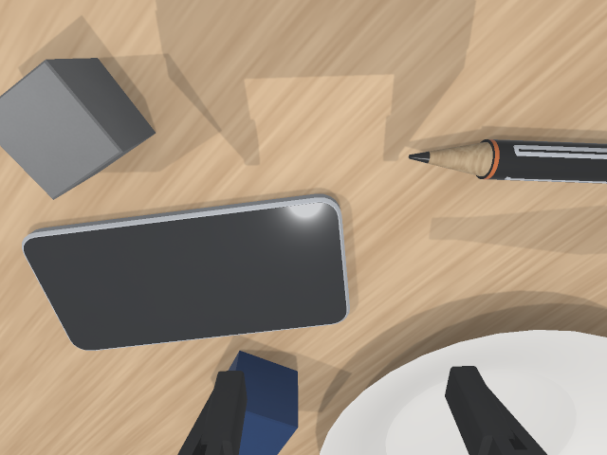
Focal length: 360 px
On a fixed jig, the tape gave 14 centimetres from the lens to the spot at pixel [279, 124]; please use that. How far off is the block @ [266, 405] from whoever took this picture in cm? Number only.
16.9

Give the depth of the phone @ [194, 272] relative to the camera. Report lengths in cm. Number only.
16

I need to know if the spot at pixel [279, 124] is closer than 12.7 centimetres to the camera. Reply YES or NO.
NO

